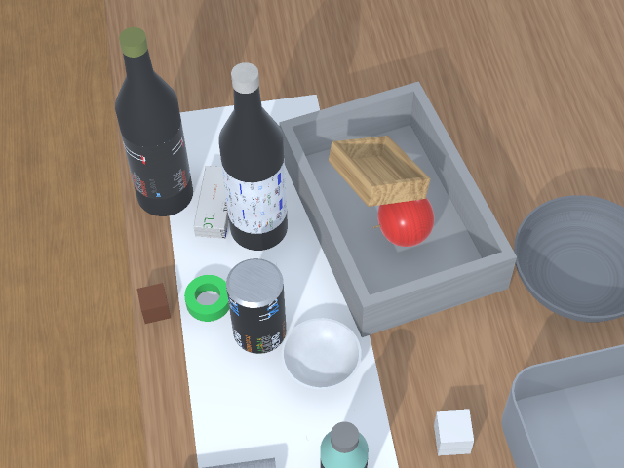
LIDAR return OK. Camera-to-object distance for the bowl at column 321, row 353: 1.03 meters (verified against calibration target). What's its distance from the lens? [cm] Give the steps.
Depth ≈ 103.0 cm (from the question)
So the depth is 103.0 cm.
